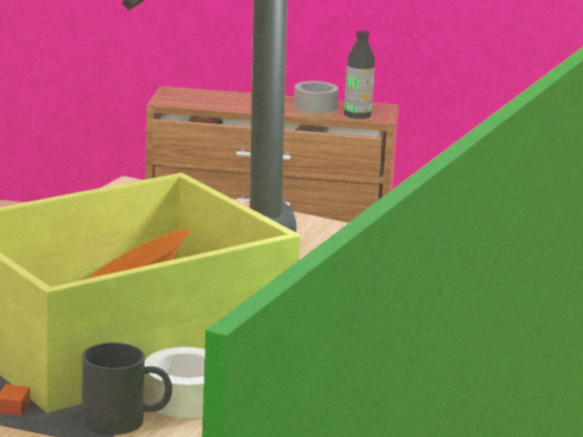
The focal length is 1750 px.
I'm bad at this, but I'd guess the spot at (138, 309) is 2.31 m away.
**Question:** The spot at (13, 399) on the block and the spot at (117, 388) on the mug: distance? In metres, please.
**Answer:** 0.15

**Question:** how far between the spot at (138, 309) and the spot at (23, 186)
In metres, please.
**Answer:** 3.03

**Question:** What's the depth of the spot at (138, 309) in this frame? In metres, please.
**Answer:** 2.3

